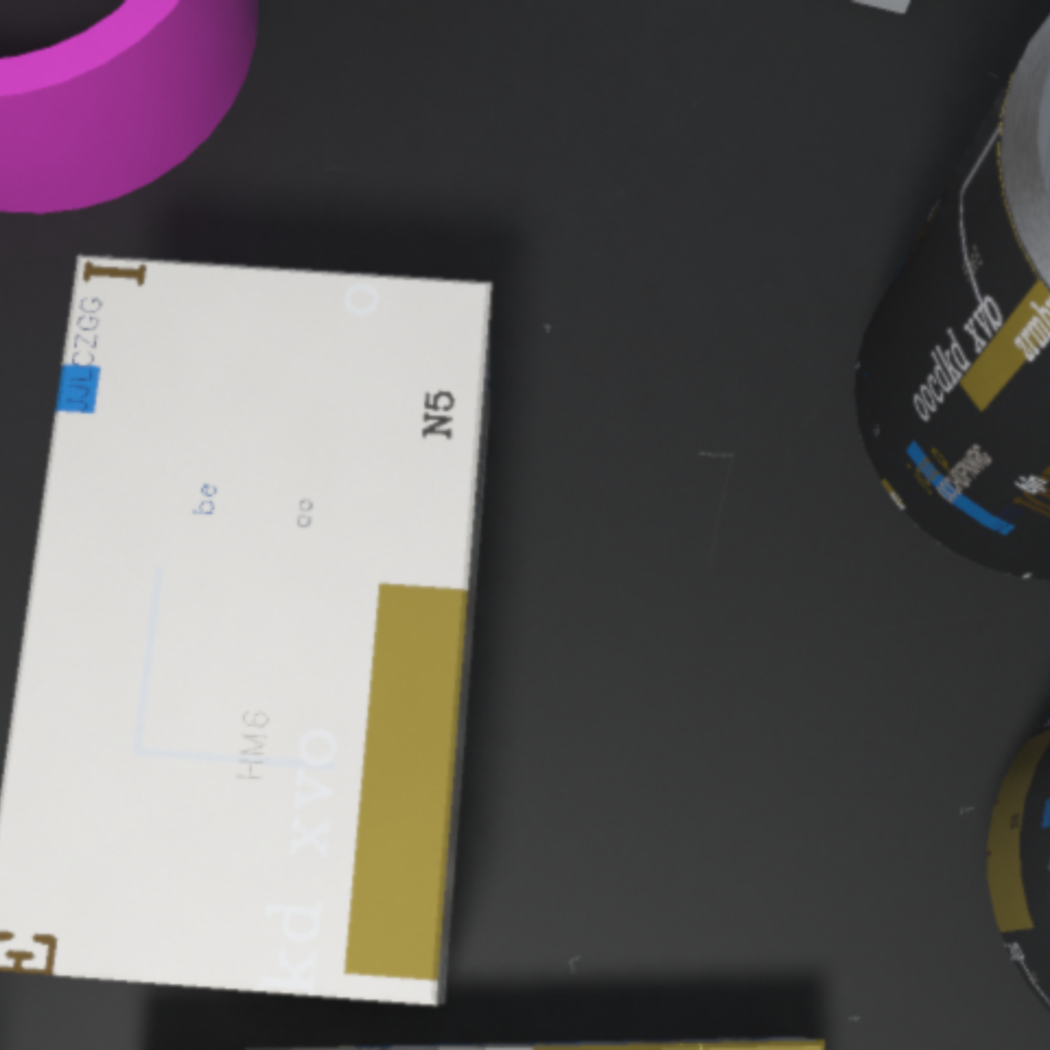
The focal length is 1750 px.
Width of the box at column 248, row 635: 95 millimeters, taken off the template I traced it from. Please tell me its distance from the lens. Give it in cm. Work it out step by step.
Actual size ~ 9.5 cm (as stated)
Edge pixels: (30, 610), (470, 644)
Size in the image = sqrt((470 - 30)**2 + (644 - 610)**2) = 441 px
Depth = focal length * actual size / size in the image = 1750 * 9.5 / 441 = 37.7 cm
